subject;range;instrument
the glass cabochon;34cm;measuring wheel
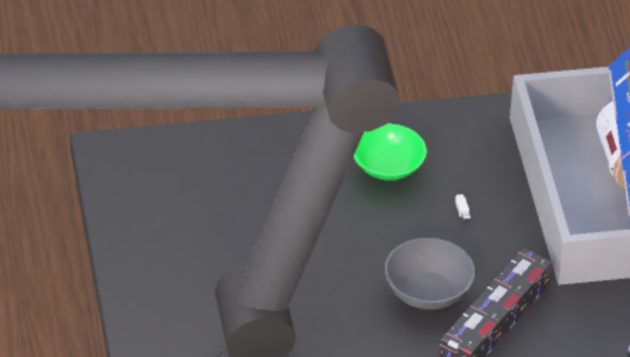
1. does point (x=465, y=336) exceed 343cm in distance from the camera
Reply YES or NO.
YES
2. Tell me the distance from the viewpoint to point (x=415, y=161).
503cm
